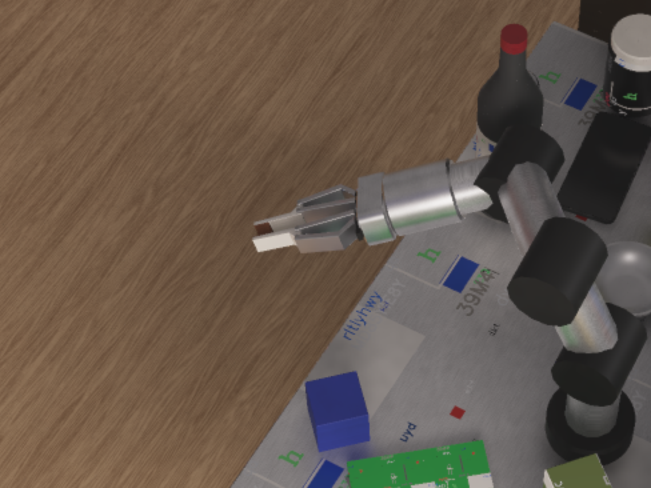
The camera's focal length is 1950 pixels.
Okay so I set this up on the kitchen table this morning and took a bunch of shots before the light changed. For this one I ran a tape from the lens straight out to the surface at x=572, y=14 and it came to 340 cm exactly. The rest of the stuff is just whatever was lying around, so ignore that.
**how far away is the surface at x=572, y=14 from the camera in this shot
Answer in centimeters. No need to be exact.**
The depth is 340 cm.

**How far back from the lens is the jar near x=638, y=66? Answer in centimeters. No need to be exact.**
That's 236 cm.

